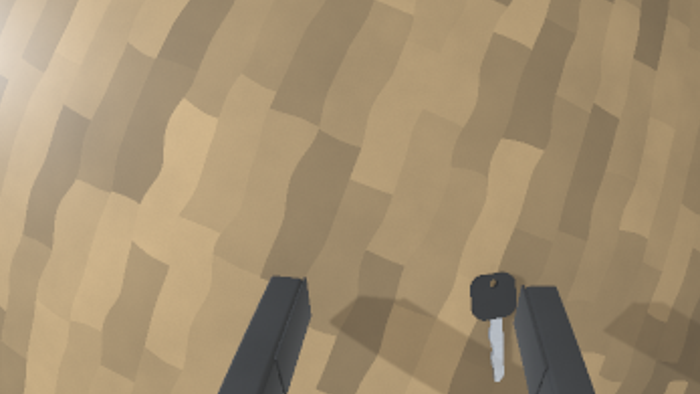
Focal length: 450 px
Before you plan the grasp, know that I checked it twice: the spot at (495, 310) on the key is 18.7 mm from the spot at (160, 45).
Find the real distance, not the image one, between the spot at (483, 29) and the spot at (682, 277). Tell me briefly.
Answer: Around 17.5 centimeters, point to point.
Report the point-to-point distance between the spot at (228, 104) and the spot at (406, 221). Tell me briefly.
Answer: Somewhere around 8.9 centimeters.
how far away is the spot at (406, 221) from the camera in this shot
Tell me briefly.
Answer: 18.5 centimeters.
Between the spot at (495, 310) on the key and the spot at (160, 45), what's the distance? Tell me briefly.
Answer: Roughly 18.7 centimeters. The 18.7 mm figure must have the wrong number or unit.
